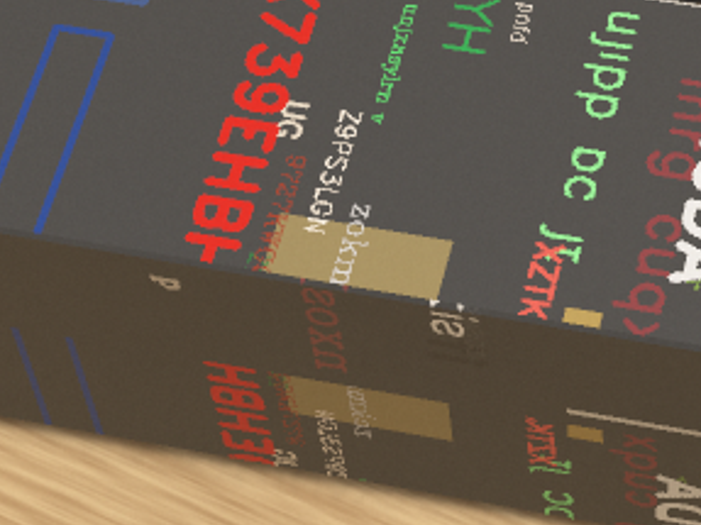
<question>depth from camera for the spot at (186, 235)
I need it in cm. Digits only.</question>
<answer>49.8</answer>
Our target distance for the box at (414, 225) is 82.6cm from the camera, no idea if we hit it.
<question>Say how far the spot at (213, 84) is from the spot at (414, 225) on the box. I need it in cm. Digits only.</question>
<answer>4.6</answer>
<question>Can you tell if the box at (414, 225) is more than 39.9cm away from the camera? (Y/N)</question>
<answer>Y</answer>
